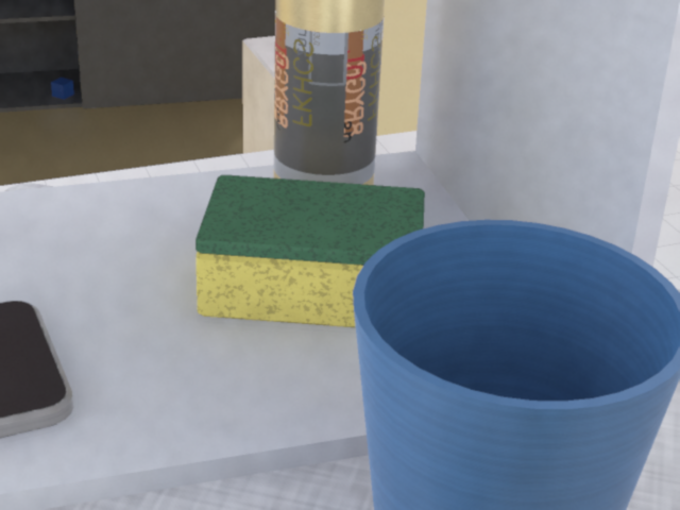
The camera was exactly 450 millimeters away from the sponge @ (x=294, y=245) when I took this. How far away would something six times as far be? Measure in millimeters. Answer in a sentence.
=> That would be 2700 millimeters.
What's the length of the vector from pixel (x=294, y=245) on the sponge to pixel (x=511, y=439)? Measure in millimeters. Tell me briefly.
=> Straight line: 180 millimeters.
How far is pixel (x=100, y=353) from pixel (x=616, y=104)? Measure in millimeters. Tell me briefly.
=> Straight line: 205 millimeters.
